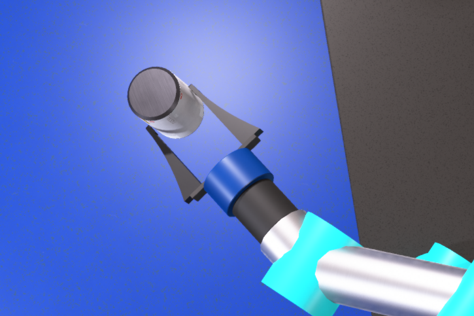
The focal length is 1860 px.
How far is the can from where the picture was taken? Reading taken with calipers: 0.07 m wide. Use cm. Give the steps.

Physical size ~ 7.0 cm, as given
Edges: (149, 125), (181, 80)
Apparent size = sqrt((181 - 149)**2 + (125 - 80)**2) = 55 px
Distance from the camera = focal length * physical size / apparent size = 1860 * 7.0 / 55 = 236.7 cm
